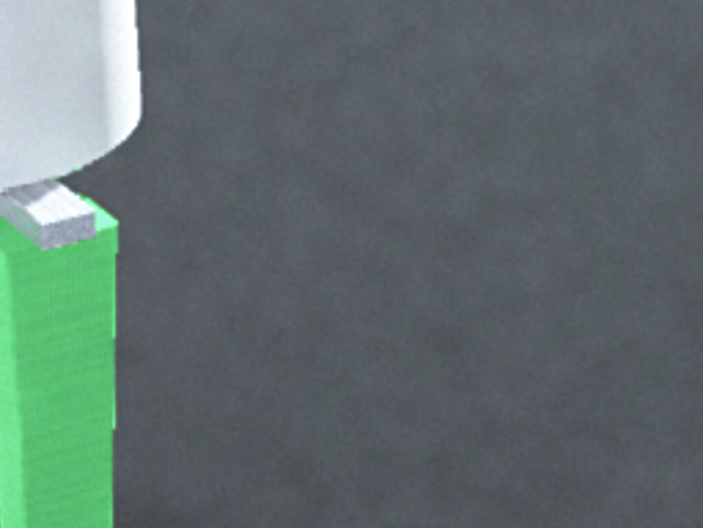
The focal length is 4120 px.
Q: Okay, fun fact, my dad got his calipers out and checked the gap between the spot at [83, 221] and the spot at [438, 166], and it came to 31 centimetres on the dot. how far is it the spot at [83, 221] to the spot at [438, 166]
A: 31 centimetres
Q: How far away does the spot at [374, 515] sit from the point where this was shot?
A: roughly 102.9 centimetres
